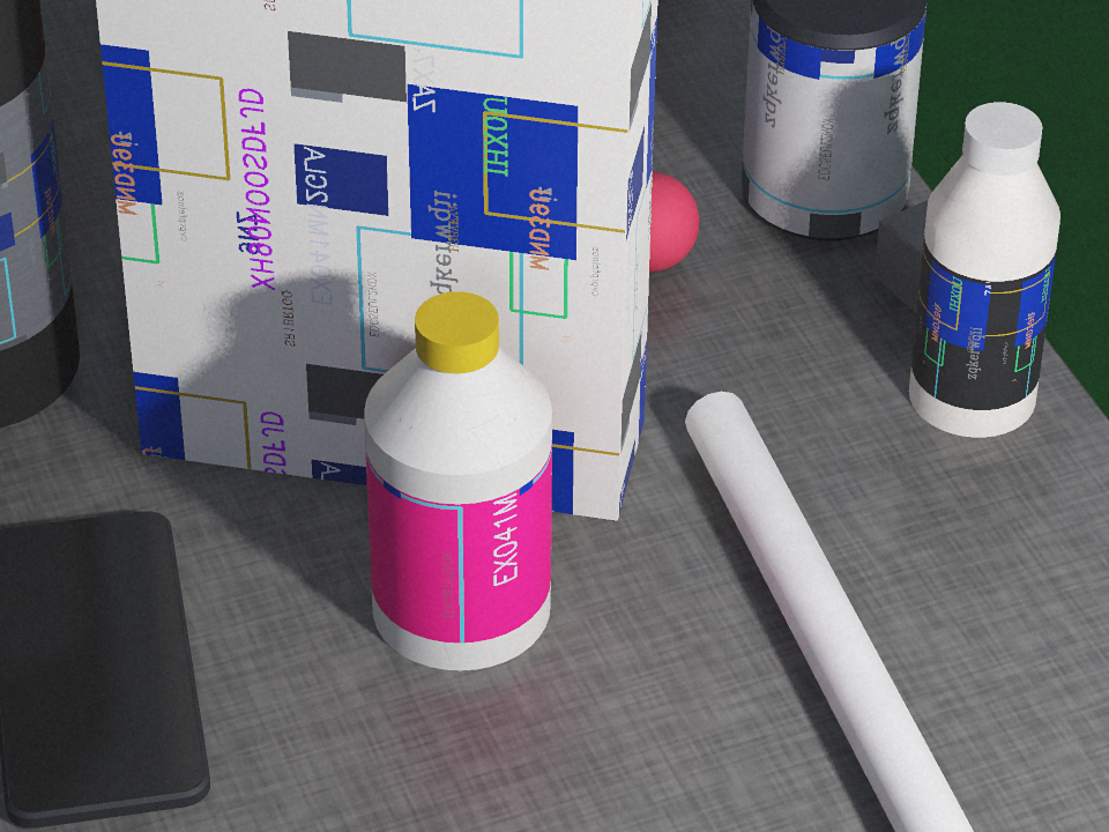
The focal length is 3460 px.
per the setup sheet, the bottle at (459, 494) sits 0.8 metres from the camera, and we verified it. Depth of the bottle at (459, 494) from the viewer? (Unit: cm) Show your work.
Distance = 80.0 cm (given)
No estimate is needed, so the answer is 80.0 cm.
